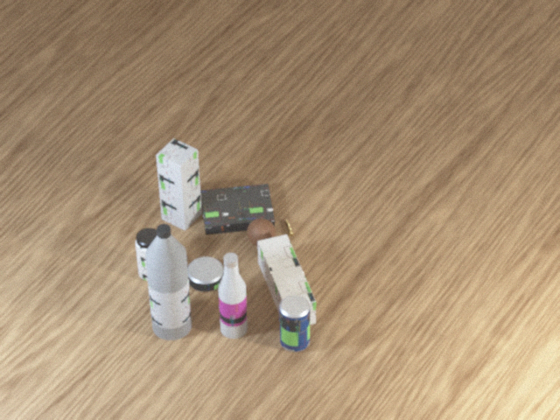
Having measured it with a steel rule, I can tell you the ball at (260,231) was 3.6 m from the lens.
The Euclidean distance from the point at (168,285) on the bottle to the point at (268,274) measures 0.27 m.
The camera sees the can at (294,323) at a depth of 3.37 m.
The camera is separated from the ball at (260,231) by 3.6 m.
